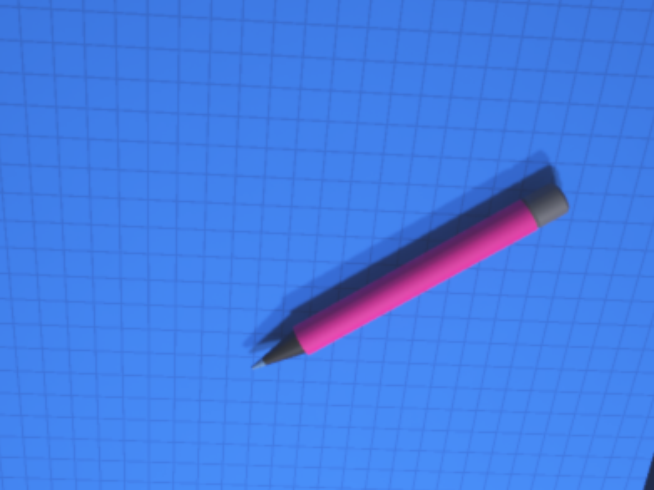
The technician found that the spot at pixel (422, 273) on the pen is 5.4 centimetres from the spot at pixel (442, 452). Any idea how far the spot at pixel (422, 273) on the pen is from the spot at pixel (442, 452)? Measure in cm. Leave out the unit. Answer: 5.4
